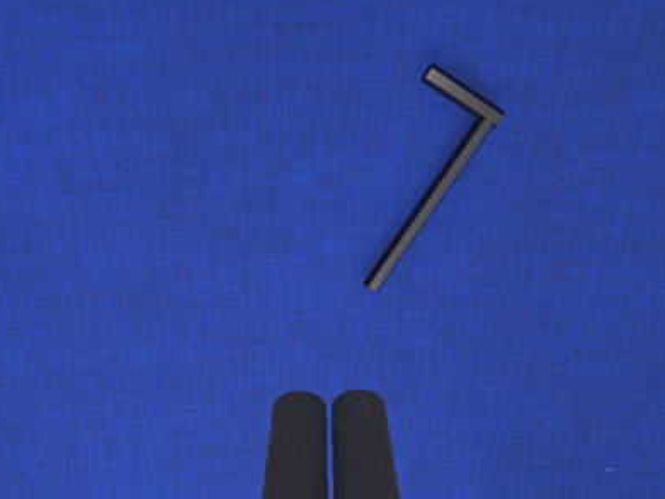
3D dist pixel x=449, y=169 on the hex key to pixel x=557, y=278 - 63 mm
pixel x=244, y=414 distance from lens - 218 mm
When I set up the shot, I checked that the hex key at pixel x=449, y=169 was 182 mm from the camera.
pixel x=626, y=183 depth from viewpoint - 192 mm
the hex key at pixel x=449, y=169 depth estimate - 182 mm
